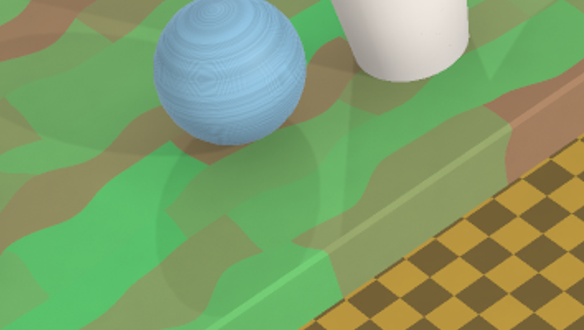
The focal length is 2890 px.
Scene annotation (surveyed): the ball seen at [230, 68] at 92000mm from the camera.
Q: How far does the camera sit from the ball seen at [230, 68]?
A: About 1168mm, going by the photo. Is 92000mm a typo?
